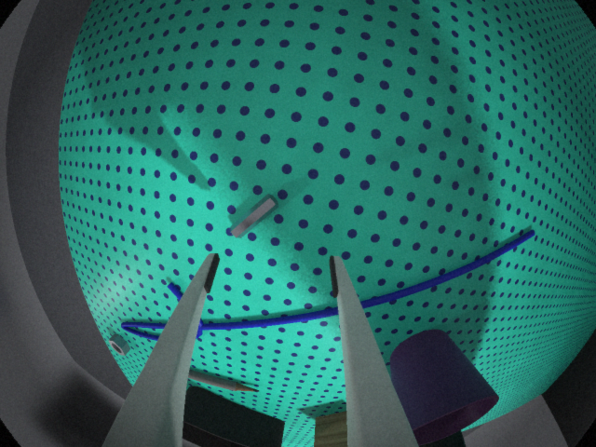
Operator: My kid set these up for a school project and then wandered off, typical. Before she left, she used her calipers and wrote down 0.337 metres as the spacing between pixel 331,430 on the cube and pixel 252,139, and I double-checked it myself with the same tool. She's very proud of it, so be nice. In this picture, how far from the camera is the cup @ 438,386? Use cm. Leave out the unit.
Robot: 10.1
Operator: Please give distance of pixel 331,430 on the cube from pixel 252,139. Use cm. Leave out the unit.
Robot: 33.7
